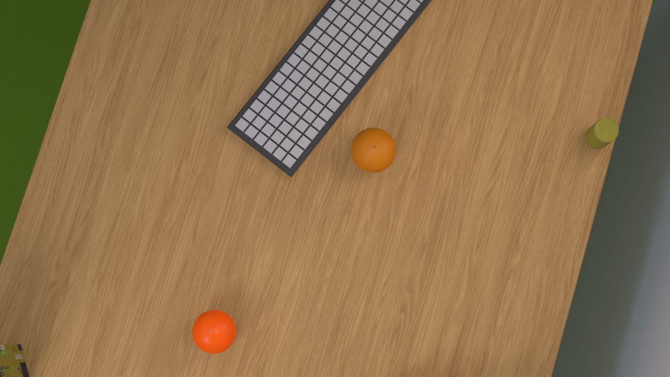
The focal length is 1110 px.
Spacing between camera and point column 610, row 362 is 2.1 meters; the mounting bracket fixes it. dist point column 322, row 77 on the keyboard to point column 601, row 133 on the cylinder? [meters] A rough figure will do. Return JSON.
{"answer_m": 0.5}
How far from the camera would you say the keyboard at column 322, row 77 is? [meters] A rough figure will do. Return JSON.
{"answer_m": 2}
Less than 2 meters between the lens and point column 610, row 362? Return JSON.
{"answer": false}
